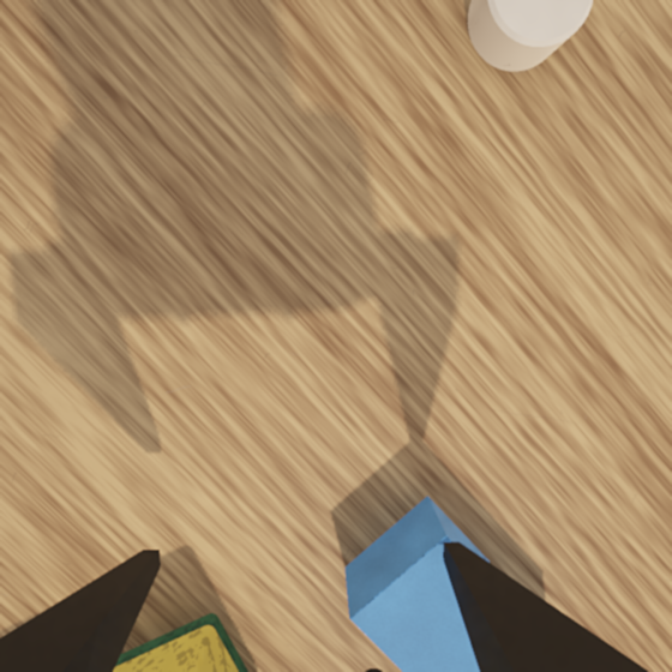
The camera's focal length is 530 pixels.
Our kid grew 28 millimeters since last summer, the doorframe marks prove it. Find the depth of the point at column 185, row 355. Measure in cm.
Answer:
roughly 19.5 centimeters
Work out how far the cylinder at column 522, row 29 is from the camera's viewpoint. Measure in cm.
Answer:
roughly 16.1 centimeters
